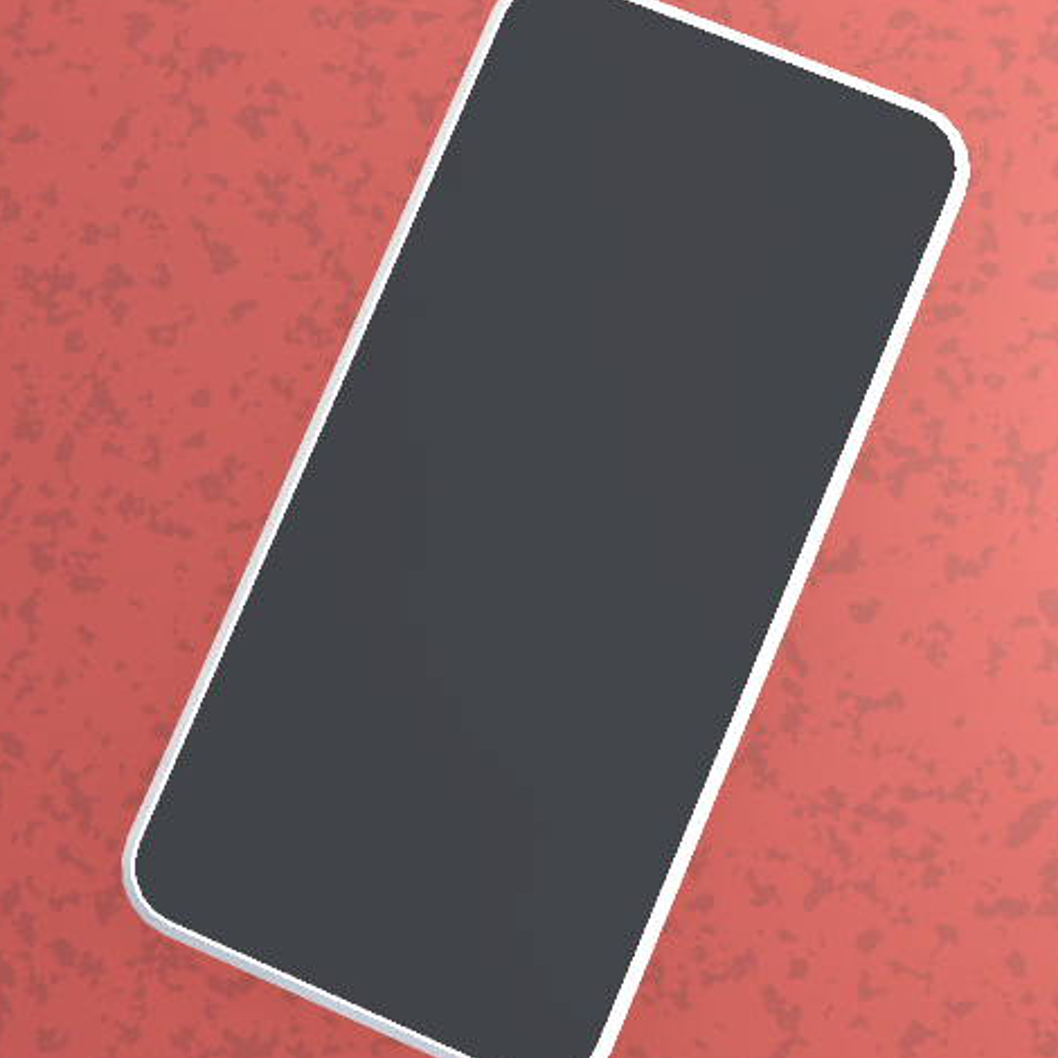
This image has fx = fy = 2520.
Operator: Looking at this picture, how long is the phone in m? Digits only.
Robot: 0.143
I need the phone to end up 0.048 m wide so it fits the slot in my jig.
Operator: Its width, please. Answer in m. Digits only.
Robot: 0.069
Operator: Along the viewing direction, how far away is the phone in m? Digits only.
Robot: 0.338
